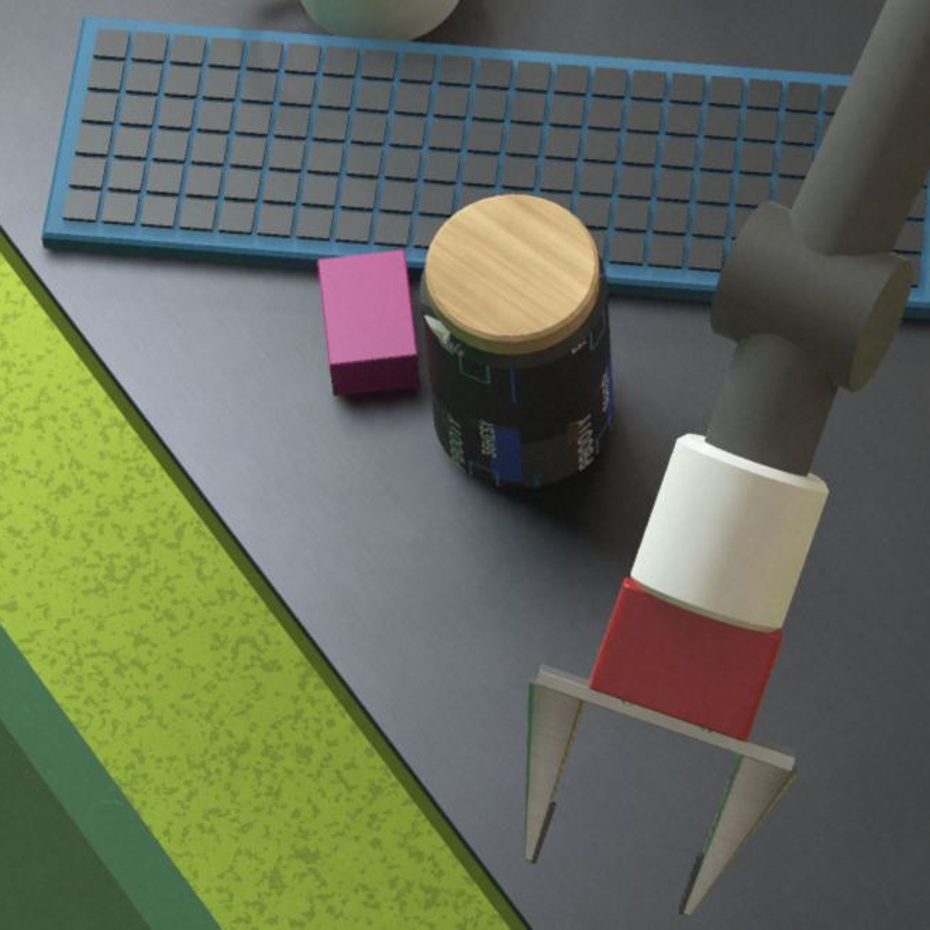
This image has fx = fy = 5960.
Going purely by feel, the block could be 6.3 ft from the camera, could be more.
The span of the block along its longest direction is 0.2 ft.
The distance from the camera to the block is 9.3 ft.
